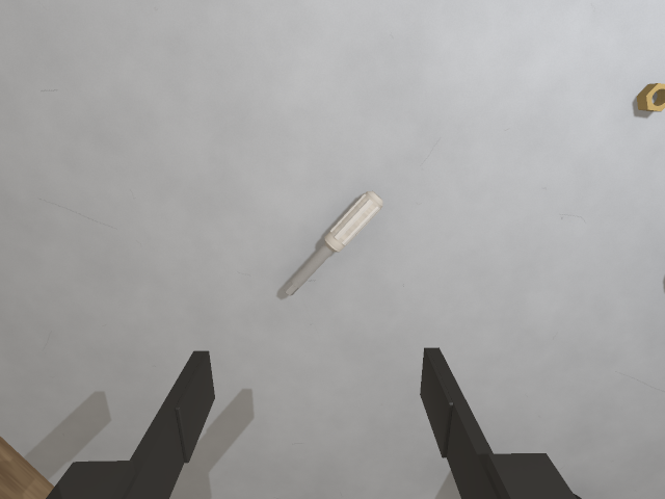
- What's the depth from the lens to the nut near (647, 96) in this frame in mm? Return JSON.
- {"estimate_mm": 237}
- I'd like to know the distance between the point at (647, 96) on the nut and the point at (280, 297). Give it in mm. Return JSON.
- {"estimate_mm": 289}
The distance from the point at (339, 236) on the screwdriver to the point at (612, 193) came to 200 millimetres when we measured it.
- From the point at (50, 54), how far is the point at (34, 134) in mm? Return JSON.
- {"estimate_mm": 54}
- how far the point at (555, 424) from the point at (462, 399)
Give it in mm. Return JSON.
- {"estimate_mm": 302}
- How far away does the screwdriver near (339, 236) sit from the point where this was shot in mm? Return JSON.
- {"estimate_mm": 257}
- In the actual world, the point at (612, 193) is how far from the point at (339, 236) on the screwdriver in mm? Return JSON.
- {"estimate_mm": 200}
